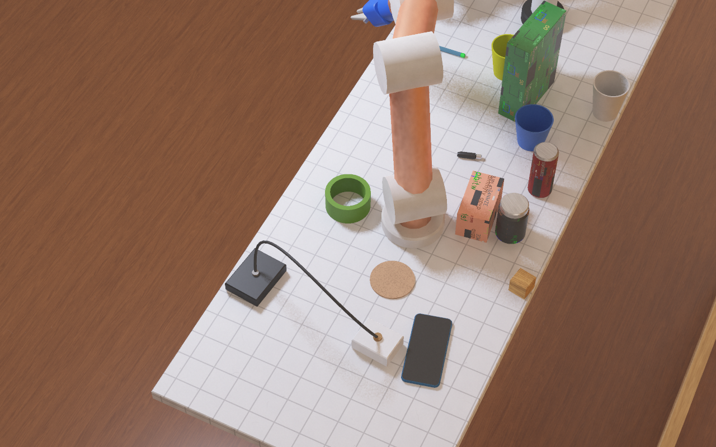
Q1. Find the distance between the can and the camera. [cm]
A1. 274

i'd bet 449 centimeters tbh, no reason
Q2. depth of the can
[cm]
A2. 274

